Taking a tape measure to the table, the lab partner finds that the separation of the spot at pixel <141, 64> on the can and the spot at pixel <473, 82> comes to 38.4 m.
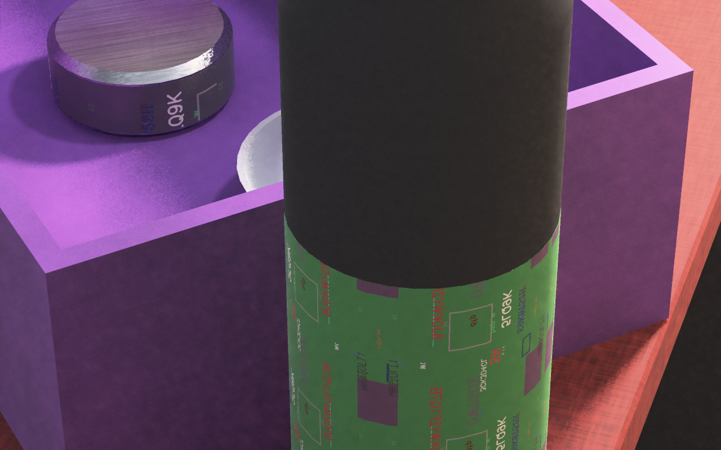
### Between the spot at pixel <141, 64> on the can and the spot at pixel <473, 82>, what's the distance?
Roughly 38.4 cm. The 38.4 m figure must have the wrong number or unit.

